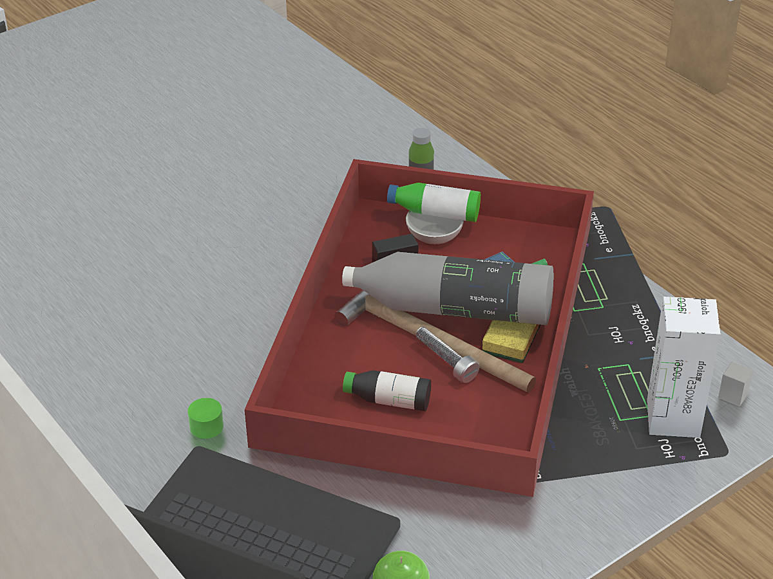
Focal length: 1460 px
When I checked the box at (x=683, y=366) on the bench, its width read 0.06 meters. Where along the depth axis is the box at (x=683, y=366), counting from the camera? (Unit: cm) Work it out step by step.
Real size = 6.0 cm, as given
Edge pixels: (653, 362), (712, 371)
Apparent size = √((712 − 653)² + (371 − 362)²) = 60 px
Depth = focal length × real size ÷ apparent size = 1460 × 6.0 ÷ 60 = 146.0 cm
